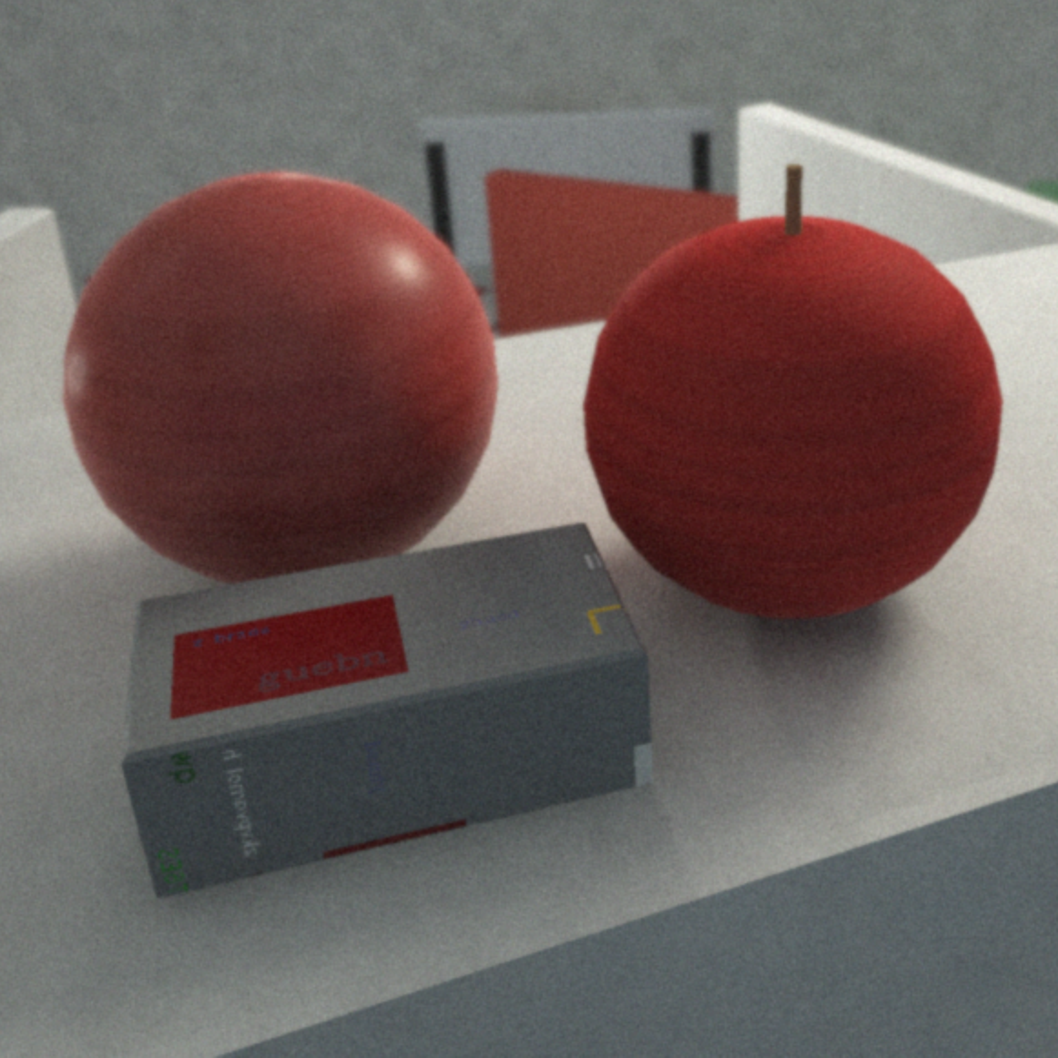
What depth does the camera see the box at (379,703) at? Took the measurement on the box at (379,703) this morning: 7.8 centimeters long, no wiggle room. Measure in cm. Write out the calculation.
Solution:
Physical size = 7.8 cm, as given
Edge pixels: (123, 755), (637, 635)
Apparent size = √((637 − 123)² + (755 − 635)²) = 528 px
Focal length ≈ 1350 px
Distance = focal length × physical size ÷ apparent size = 1350 × 7.8 ÷ 528 = 19.9 cm
